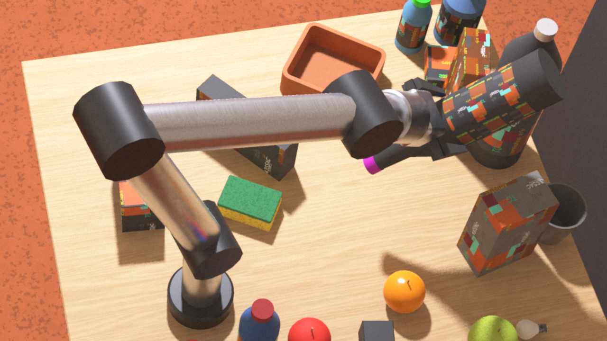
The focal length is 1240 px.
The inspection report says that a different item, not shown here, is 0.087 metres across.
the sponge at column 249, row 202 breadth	0.06 metres
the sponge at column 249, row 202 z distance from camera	1.85 metres
